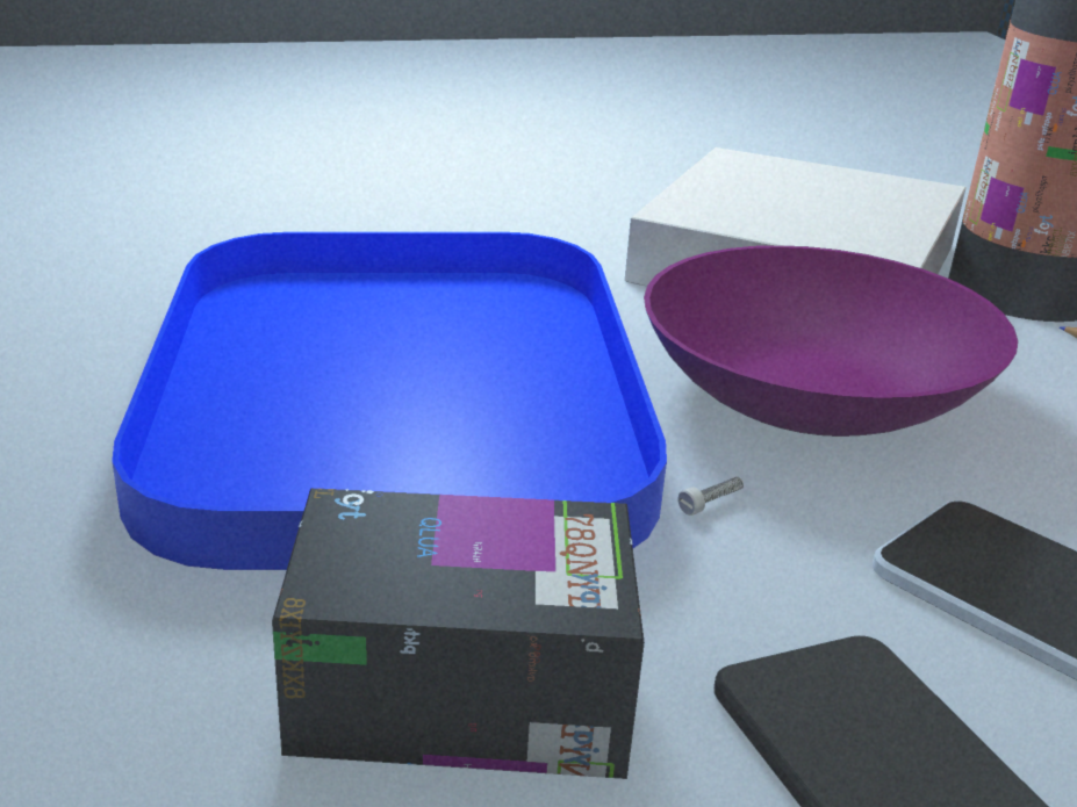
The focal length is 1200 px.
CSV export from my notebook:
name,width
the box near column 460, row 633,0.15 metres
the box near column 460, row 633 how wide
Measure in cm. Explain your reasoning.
Physical size ≈ 15.0 cm, as given
No estimate is needed, so the answer is 15.0 cm.
